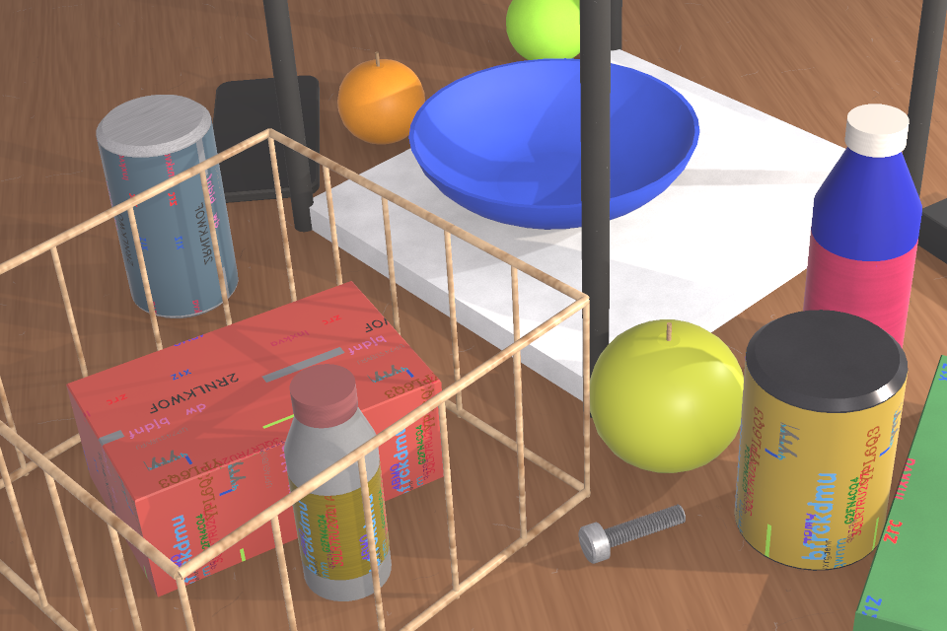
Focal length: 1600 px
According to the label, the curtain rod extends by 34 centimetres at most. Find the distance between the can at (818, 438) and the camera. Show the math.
True size ≈ 7.2 cm
Endpoints: (739, 434), (896, 445)
Apparent size = √((896 − 739)² + (445 − 434)²) = 157 px
Depth = focal length × true size / apparent size = 1600 × 7.2 / 157 = 73.4 cm
